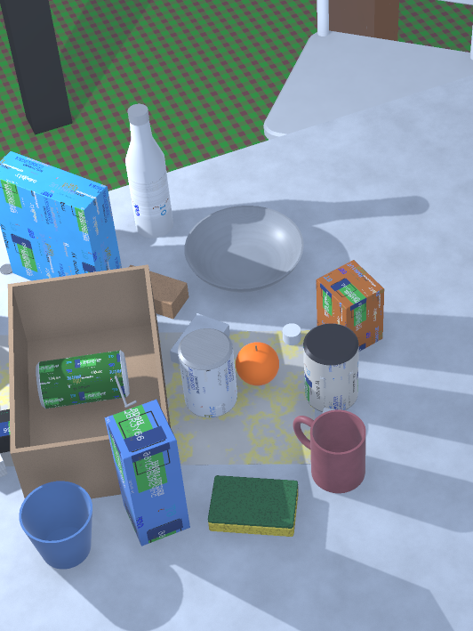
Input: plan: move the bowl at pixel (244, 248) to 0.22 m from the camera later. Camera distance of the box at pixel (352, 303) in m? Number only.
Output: 1.76
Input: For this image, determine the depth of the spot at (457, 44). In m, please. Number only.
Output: 3.84
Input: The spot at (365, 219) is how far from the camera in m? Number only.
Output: 2.02
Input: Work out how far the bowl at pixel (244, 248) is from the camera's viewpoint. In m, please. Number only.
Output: 1.99
